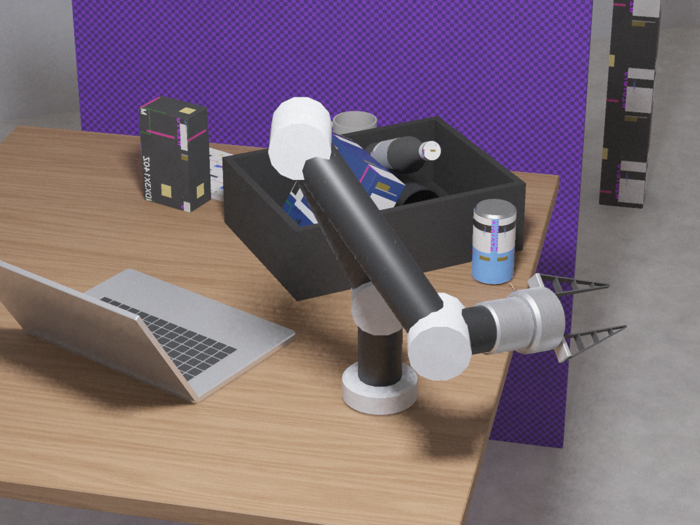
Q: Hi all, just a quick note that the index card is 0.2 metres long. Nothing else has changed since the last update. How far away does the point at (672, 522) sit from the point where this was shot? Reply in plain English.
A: Measured from the camera, the point at (672, 522) is 3.6 metres away.
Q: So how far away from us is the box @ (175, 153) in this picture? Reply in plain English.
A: The distance between the lens and the box @ (175, 153) is 3 metres.
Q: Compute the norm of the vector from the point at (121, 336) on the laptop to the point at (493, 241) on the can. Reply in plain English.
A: The point at (121, 336) on the laptop and the point at (493, 241) on the can are 0.6 metres apart.
